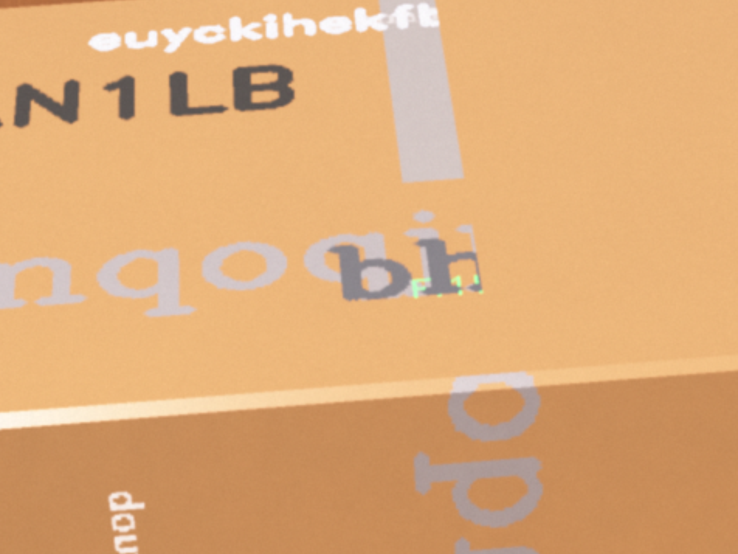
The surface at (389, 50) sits 0.25 meters from the camera.
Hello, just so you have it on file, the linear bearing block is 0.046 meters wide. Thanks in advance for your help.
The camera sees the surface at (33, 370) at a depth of 0.213 meters.
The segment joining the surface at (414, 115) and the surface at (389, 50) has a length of 0.011 meters.
